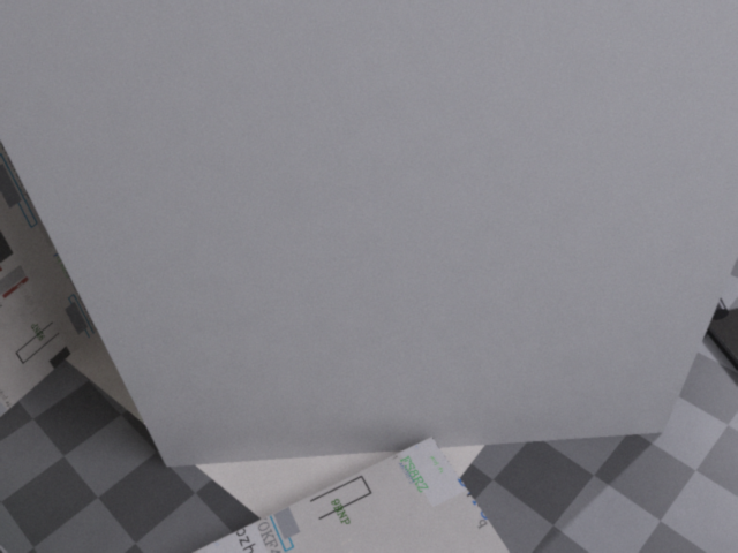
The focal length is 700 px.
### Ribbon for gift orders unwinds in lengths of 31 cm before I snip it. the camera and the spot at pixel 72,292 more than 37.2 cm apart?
yep

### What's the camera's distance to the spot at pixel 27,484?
45 cm

